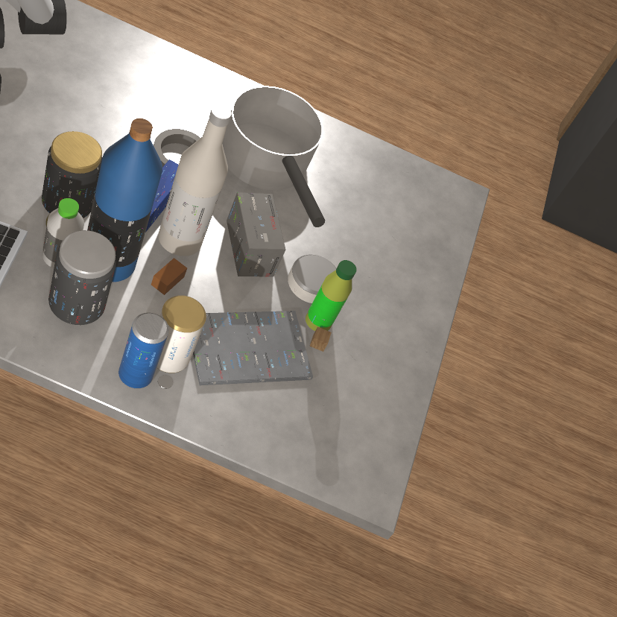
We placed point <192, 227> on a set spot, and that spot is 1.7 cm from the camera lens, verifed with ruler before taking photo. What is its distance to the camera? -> That 1.7 cm doesn't fit this picture. I'd estimate 1.69 metres.
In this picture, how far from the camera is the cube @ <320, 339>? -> Around 1.7 metres.
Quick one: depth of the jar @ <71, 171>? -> Roughly 1.62 metres from the viewpoint.
